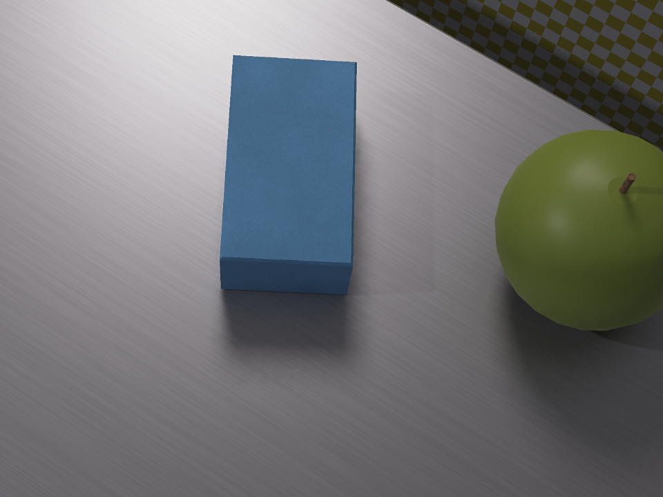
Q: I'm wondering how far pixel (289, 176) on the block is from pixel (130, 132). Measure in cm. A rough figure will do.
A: 7 cm
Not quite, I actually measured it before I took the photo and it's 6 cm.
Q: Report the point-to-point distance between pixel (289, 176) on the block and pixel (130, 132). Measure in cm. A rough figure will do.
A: 6 cm
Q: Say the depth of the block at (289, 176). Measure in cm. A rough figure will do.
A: 35 cm
